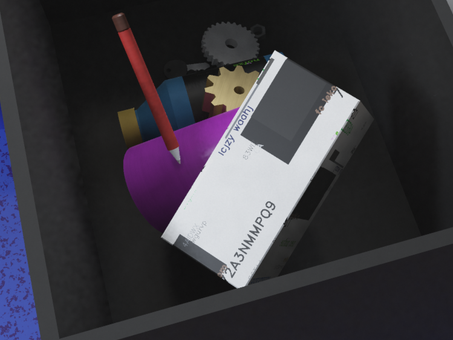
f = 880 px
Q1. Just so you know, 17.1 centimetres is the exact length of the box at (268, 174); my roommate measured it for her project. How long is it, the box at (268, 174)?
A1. 17.1 centimetres

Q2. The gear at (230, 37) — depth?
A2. 99.8 centimetres

